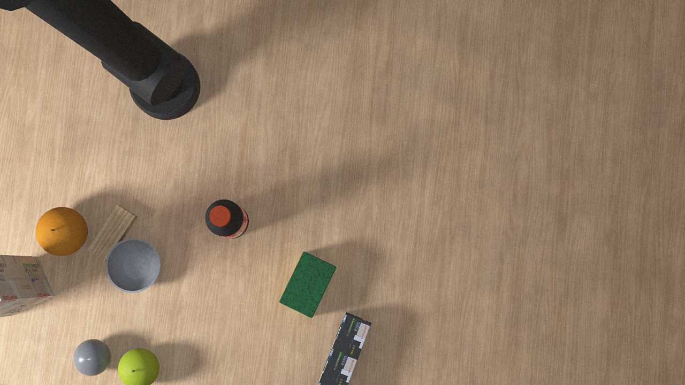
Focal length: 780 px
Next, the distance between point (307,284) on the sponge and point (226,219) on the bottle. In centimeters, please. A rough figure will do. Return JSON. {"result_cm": 18}
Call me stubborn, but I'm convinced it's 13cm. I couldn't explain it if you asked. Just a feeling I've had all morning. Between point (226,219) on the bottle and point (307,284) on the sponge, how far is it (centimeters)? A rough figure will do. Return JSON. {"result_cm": 18}
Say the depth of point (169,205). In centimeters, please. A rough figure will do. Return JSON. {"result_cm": 127}
